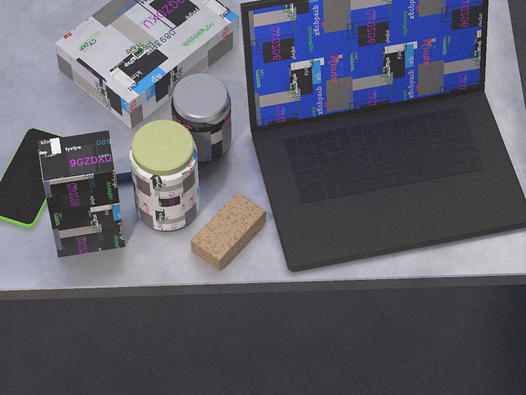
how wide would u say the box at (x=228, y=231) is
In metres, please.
It measures about 0.06 m.
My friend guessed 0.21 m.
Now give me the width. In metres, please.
0.06 m
